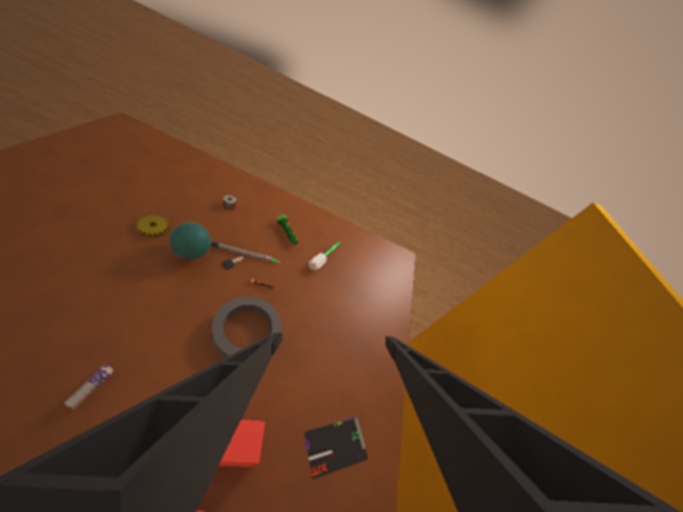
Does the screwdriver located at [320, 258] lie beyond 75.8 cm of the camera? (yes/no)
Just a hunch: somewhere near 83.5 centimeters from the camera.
No
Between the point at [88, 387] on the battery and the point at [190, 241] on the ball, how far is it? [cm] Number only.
23.1
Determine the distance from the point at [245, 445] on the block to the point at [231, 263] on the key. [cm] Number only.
30.6
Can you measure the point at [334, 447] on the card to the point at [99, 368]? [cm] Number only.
33.2
